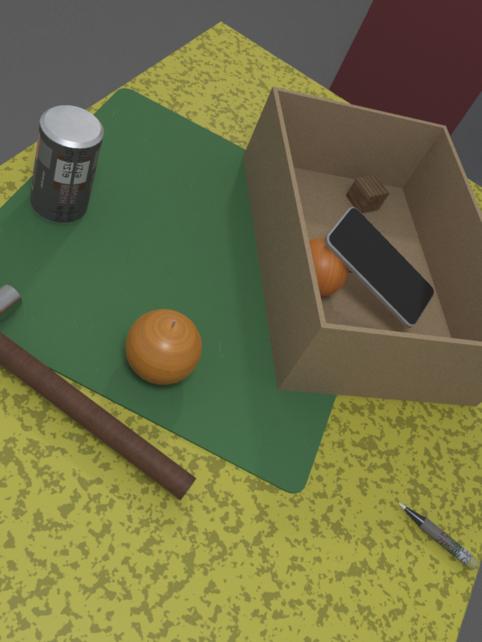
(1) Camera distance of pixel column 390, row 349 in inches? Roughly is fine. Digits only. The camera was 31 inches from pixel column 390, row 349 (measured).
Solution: 31
